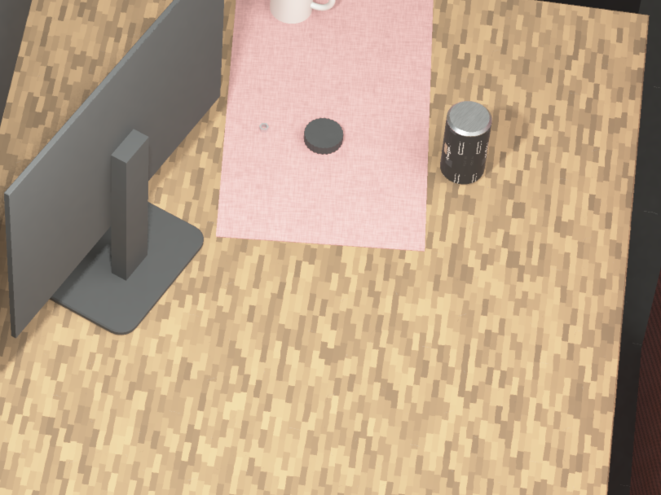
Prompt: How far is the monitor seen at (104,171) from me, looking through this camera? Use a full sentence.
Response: The monitor seen at (104,171) has a depth from the camera of 4.12 m.

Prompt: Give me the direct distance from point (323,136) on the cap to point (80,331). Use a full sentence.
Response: The distance from point (323,136) on the cap to point (80,331) is 0.49 m.

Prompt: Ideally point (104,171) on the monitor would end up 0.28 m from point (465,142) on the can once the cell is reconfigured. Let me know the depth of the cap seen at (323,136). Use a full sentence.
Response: The depth of the cap seen at (323,136) is 4.49 m.

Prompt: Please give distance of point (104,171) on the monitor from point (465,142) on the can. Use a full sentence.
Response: A straight line from point (104,171) on the monitor to point (465,142) on the can would be 0.57 m long.

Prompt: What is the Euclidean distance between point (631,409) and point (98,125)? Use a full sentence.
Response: A straight line from point (631,409) to point (98,125) would be 1.61 m long.

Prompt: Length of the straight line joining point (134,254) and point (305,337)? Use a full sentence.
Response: A straight line from point (134,254) to point (305,337) would be 0.27 m long.

